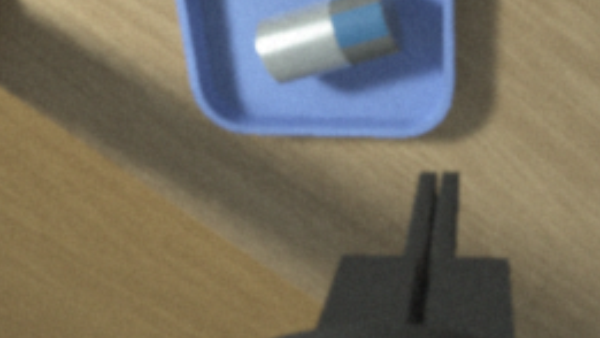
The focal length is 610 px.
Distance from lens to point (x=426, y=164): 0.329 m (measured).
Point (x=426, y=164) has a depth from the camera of 0.329 m.
